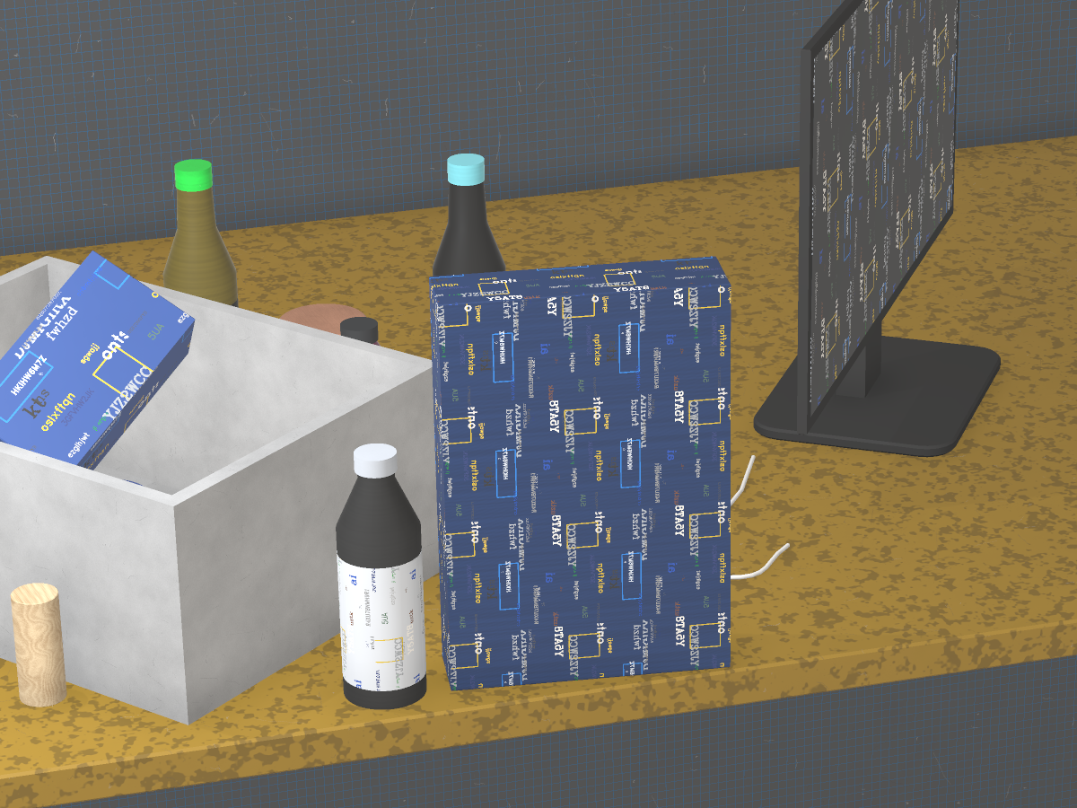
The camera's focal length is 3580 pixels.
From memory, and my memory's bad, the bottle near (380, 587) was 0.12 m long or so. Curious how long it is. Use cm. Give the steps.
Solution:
Distance from the camera ~ 250.5 cm
Endpoints: (374, 443), (386, 710)
Span in pixels = sqrt((386 - 374)**2 + (710 - 443)**2) = 267 px
Physical span = distance from the camera * span in pixels / focal length = 250.5 * 267 / 3580 = 18.7 cm
